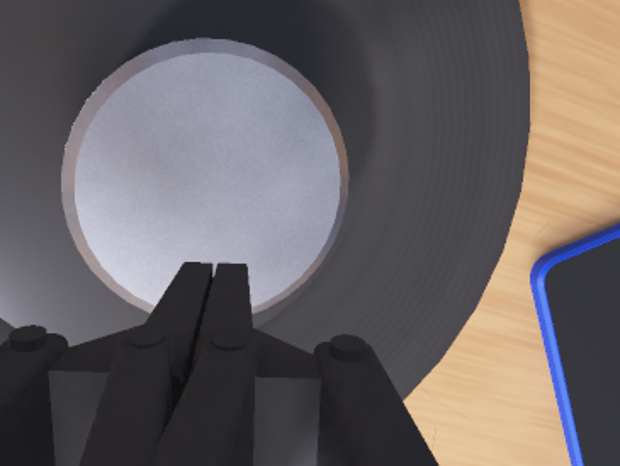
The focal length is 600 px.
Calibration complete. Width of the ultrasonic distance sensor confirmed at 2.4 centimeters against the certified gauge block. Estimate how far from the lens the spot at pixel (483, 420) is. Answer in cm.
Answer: 26.8
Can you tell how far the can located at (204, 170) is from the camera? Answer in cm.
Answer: 17.1
